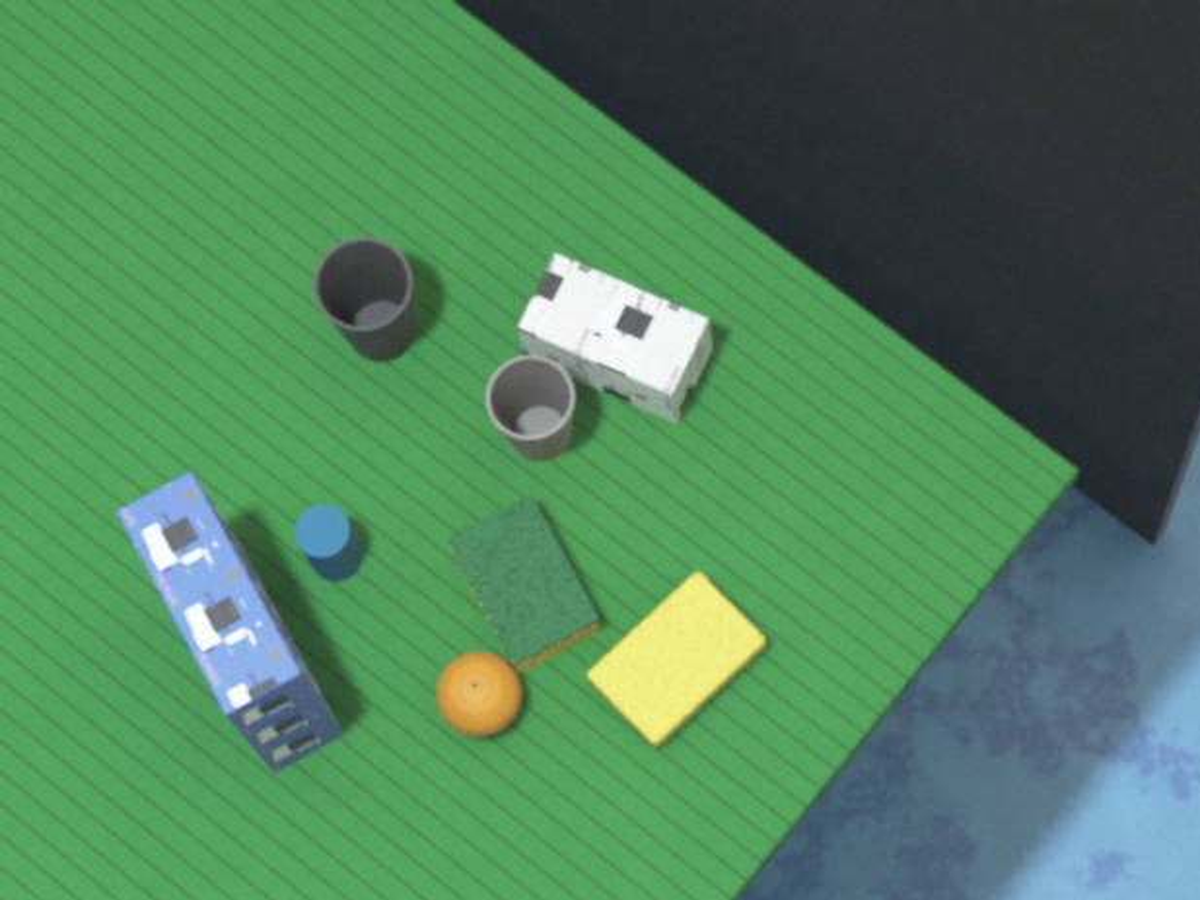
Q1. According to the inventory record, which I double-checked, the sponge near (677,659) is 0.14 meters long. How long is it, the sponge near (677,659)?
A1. 0.14 meters

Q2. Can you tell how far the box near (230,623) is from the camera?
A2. 2.87 meters

